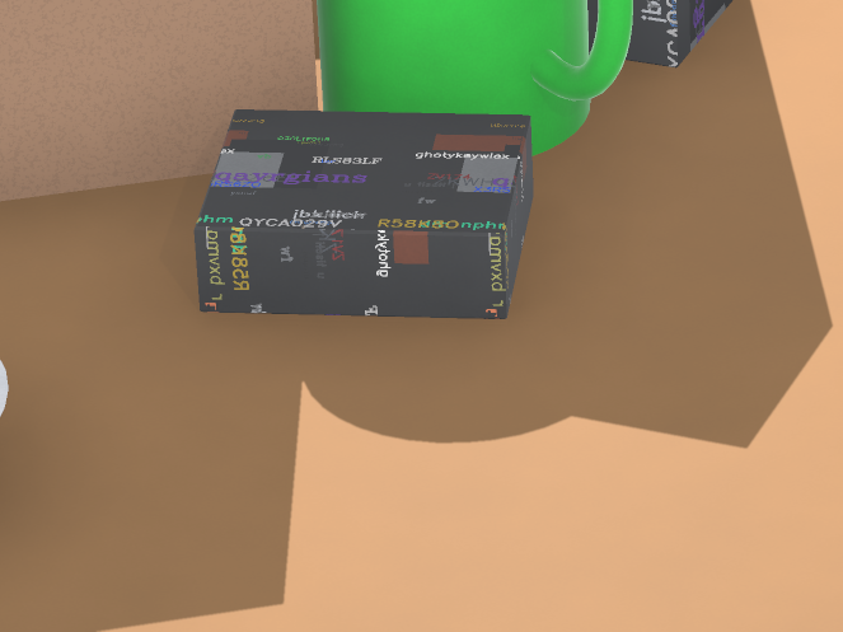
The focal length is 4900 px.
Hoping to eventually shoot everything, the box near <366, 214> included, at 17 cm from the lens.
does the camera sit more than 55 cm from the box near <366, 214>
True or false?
true
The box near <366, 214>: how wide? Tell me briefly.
The box near <366, 214> measures 9 cm across.
